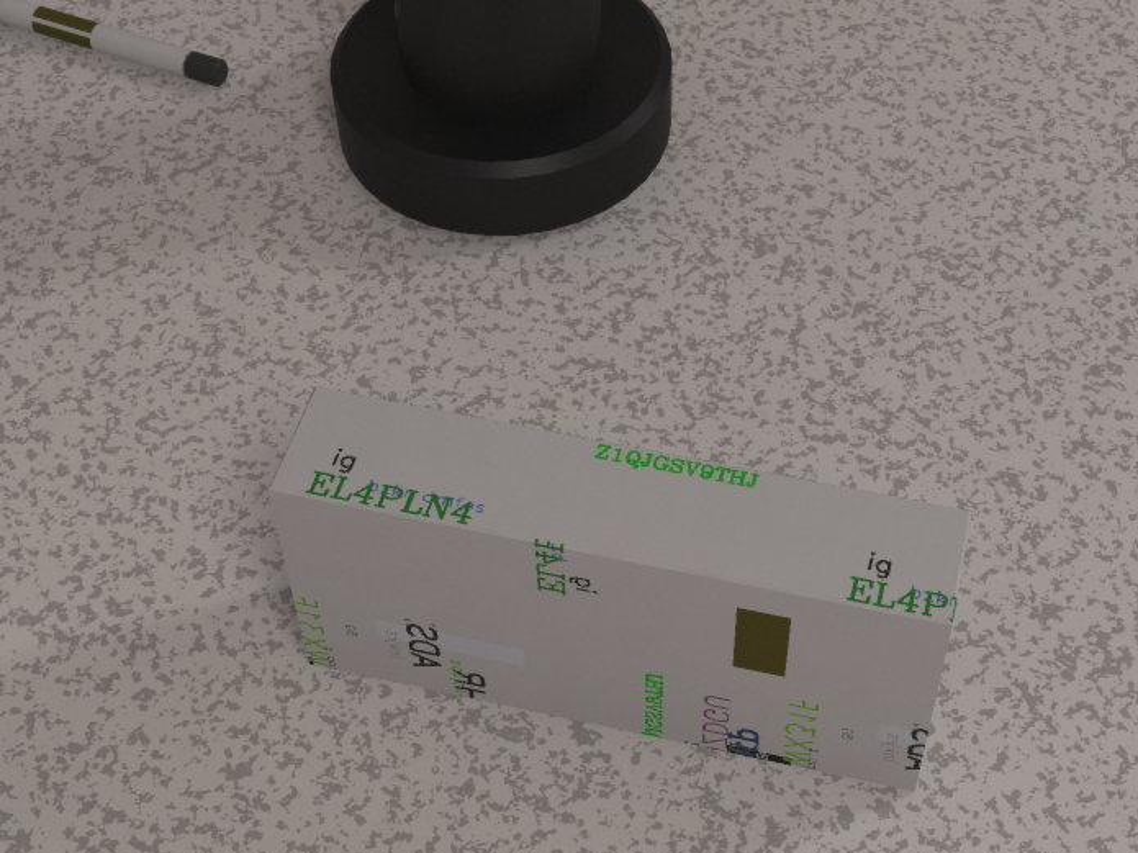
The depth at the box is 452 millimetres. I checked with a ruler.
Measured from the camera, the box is 452 millimetres away.
